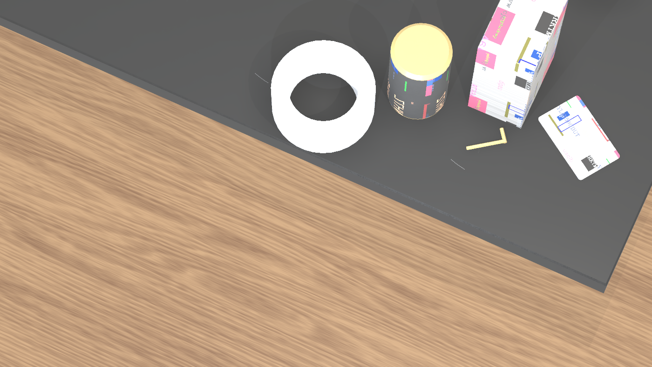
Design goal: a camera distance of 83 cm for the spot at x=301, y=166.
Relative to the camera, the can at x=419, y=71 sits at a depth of 236 cm.
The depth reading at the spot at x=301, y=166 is 322 cm.
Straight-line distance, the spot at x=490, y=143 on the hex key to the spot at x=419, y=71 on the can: 15 cm.
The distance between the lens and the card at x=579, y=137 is 246 cm.
